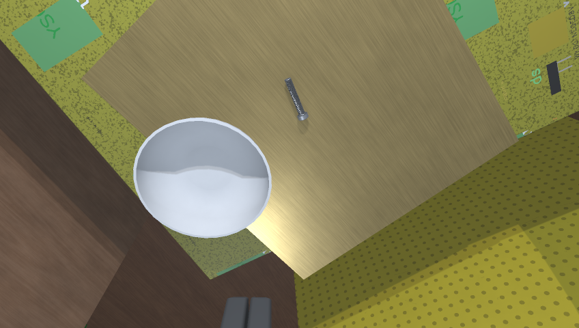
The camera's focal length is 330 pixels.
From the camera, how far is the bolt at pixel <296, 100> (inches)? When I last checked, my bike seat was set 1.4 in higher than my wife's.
Approximately 14.6 in.
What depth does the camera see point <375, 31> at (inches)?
Approximately 13.9 in.
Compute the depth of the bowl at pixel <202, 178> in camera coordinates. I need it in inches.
Approximately 16.3 in.
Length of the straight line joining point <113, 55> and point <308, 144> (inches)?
Approximately 9.2 in.
